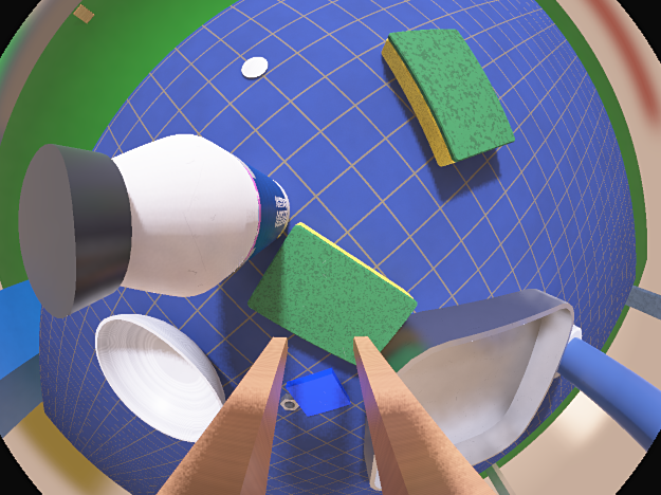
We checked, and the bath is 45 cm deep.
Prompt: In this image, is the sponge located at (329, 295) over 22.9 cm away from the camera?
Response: Nope

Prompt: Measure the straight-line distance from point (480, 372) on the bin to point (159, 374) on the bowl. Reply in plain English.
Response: Around 35.8 cm, point to point.

